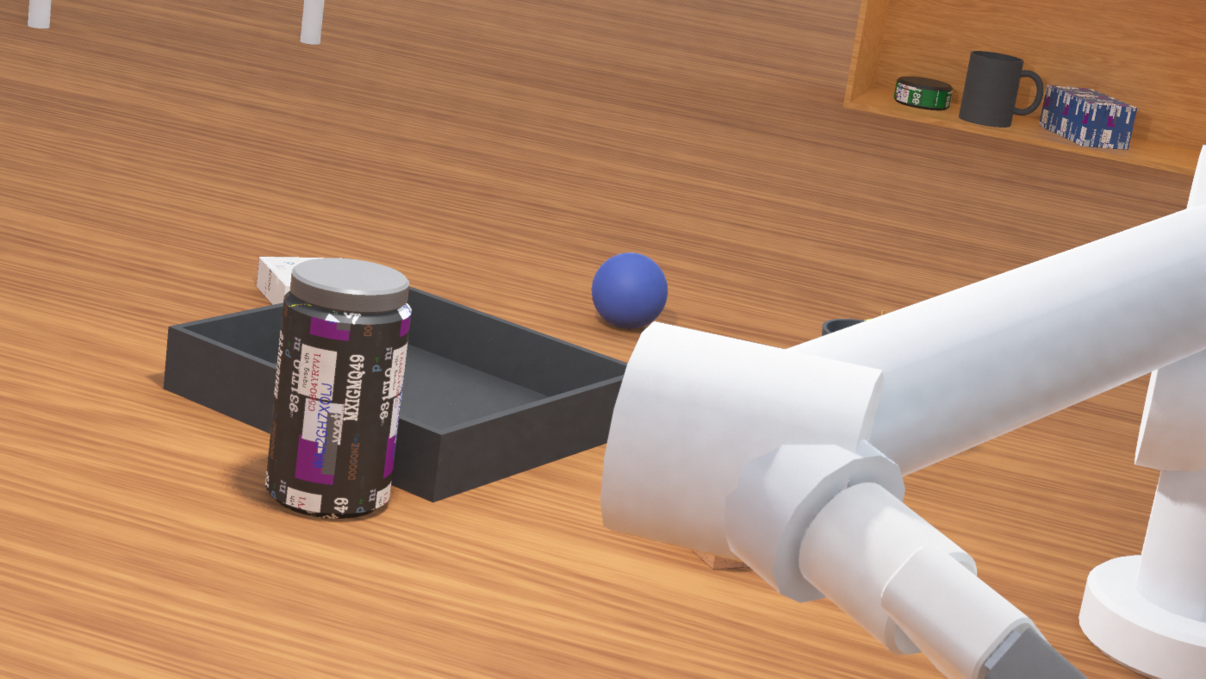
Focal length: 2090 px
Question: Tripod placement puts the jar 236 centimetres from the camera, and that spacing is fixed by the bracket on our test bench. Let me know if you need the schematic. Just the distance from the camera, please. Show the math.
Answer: Distance from the camera = 236.0 cm, as given
There's nothing to calculate: the depth is 236.0 cm.
